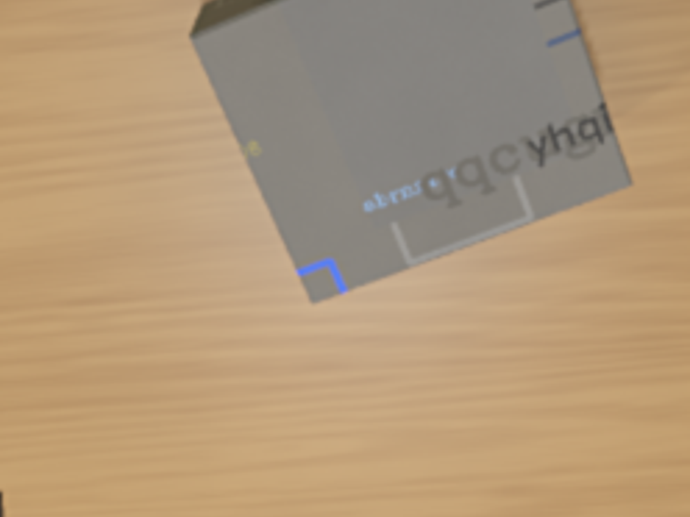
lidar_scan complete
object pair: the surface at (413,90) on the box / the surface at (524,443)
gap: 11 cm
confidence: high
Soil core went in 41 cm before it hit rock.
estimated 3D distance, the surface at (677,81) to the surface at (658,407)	8 cm
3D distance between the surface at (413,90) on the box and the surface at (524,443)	11 cm
